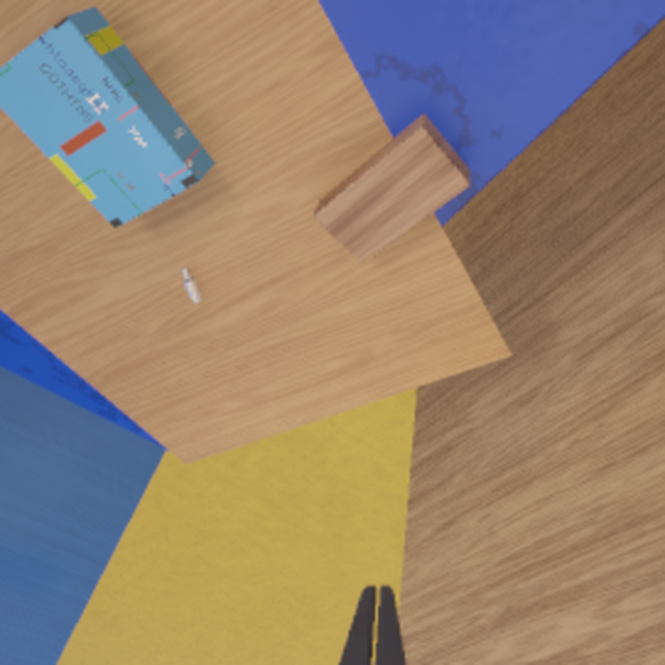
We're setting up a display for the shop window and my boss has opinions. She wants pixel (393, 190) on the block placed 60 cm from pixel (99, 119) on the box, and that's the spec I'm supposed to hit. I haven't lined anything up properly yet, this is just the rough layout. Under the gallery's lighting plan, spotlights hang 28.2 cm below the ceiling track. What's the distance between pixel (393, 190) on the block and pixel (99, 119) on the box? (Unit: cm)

17.8 centimeters.

